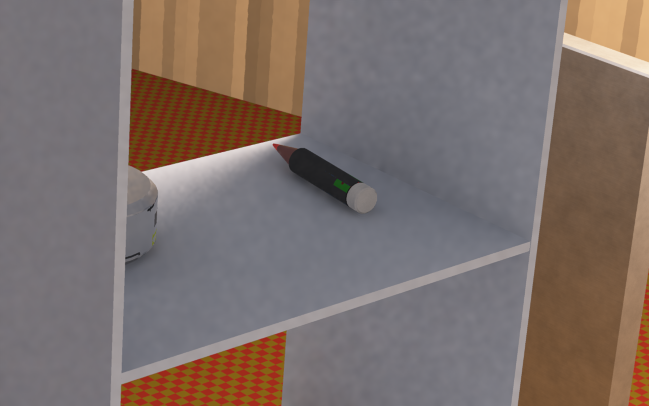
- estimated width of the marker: 16 millimeters
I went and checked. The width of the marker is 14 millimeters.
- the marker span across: 14 millimeters
